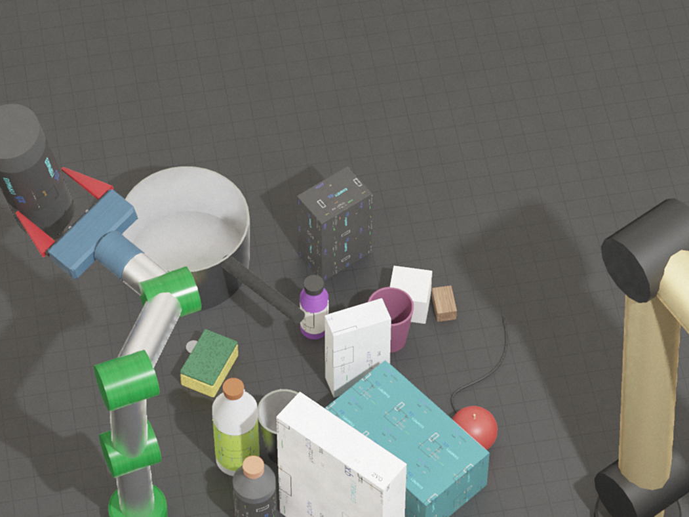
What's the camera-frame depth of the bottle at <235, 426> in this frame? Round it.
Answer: 395 centimeters, roughly.
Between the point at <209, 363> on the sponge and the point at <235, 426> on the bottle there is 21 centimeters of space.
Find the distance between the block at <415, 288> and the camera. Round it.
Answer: It's 423 centimeters away.
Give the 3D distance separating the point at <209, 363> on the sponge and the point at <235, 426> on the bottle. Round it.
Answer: I get 21 centimeters.
